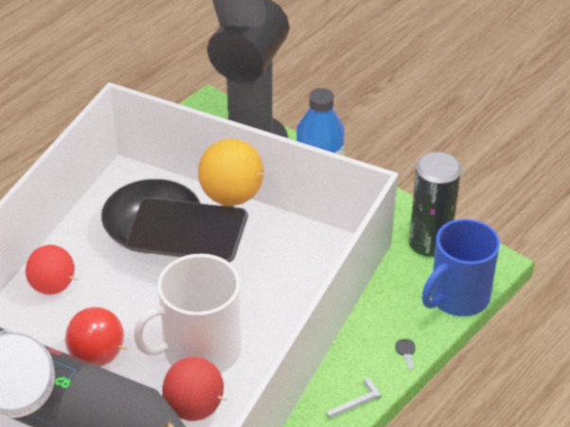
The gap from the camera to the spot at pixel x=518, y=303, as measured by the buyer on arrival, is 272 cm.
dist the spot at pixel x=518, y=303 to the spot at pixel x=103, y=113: 118 cm.
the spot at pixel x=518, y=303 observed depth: 272 cm.
